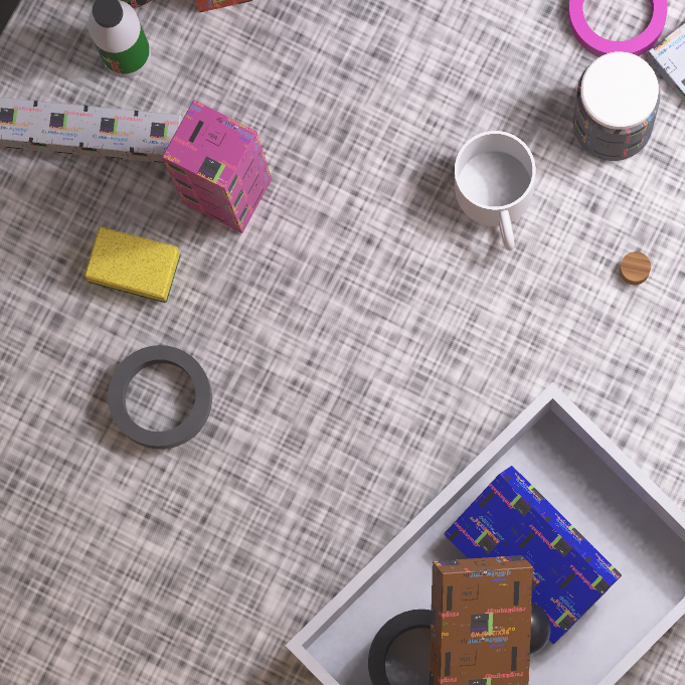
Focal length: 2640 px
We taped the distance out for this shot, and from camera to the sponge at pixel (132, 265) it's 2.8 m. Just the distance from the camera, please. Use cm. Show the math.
Depth = 280.0 cm (as stated)
Answer: 280.0 cm
